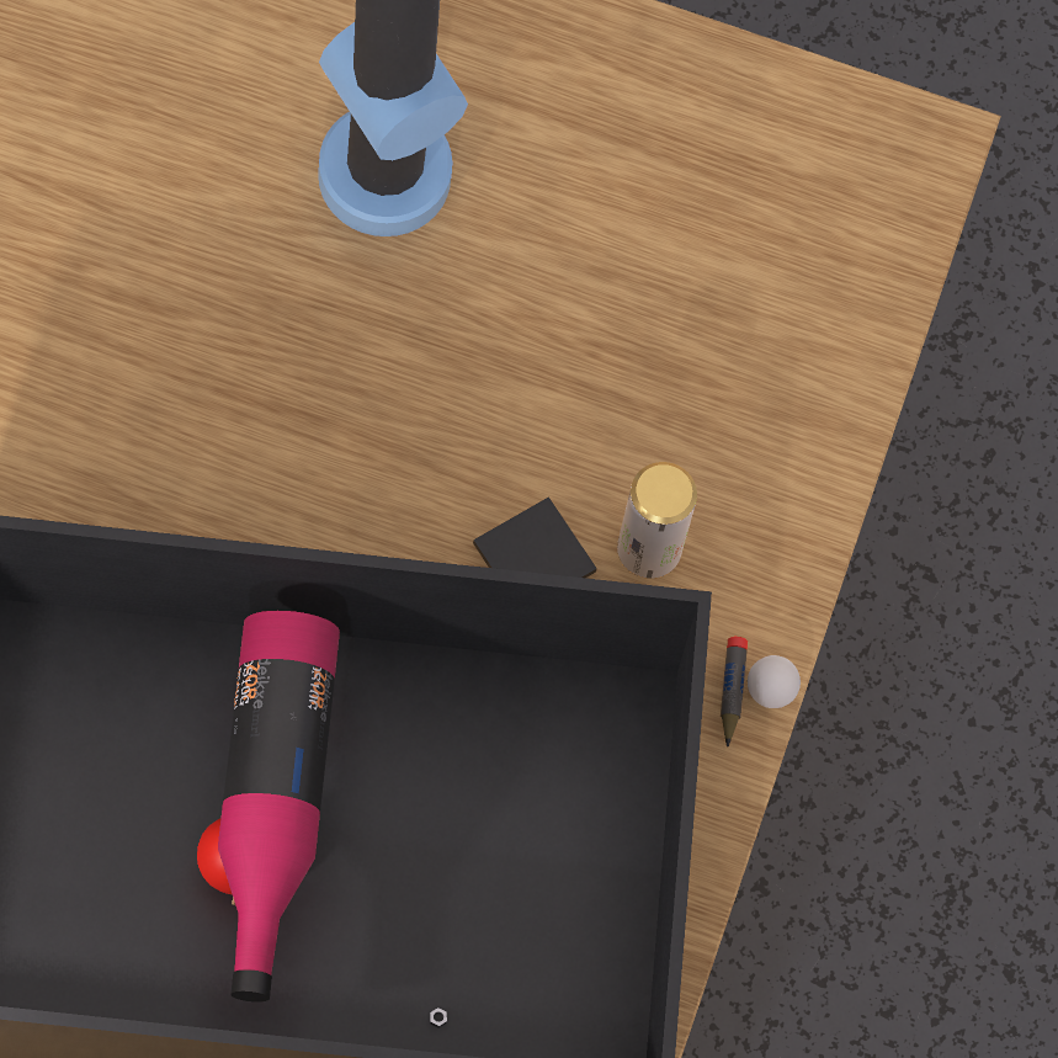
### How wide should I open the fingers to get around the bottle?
roughly 0.07 meters

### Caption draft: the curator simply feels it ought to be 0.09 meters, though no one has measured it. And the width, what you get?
0.07 meters wide.

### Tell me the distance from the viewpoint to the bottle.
It's 3.71 meters away.

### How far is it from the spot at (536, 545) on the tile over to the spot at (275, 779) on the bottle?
Somewhere around 0.35 meters.

